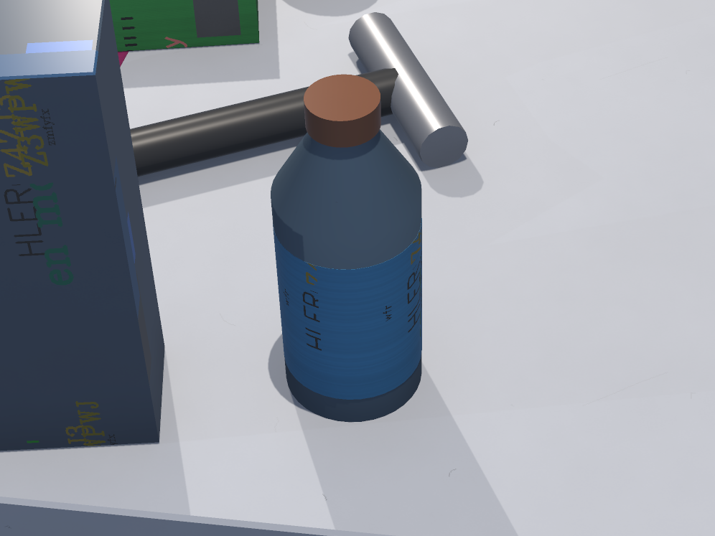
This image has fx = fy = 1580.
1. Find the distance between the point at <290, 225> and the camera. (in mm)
633 mm
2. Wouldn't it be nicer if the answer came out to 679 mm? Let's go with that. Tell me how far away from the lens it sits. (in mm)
633 mm
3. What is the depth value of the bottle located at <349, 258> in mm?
633 mm
